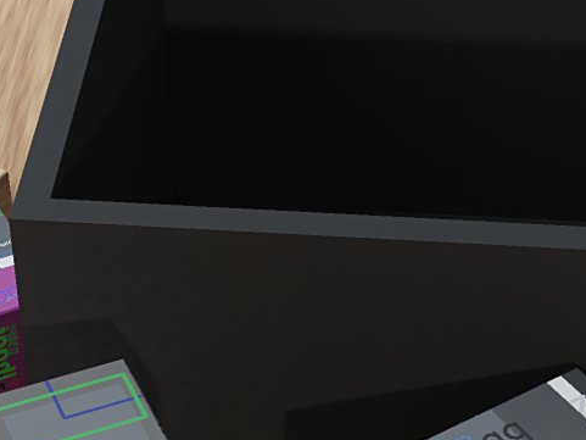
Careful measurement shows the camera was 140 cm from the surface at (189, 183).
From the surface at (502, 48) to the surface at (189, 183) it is 25 cm.
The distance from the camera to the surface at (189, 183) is 140 cm.
